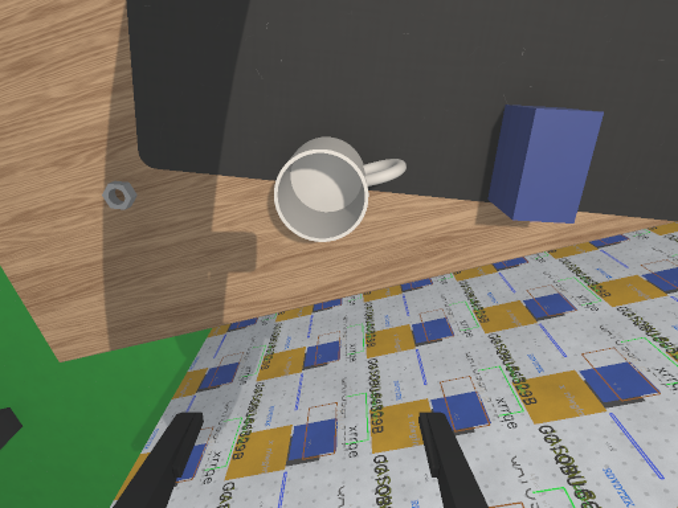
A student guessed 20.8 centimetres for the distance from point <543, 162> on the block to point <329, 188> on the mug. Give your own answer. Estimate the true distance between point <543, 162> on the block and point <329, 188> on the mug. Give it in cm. 19.5
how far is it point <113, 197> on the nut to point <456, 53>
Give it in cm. 36.3
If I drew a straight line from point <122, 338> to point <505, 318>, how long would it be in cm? 57.5
